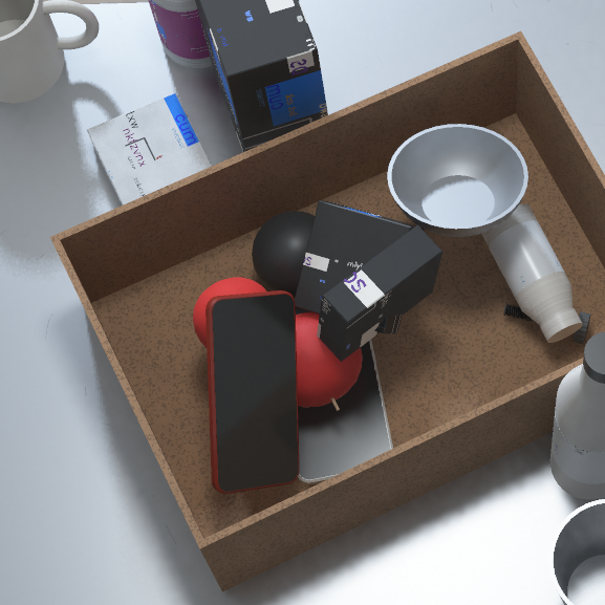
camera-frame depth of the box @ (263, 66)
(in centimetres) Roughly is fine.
Roughly 139cm.
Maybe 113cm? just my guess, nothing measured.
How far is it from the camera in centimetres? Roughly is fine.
Depth: 139cm.
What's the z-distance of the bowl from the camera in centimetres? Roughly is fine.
The bowl sits about 146cm away.
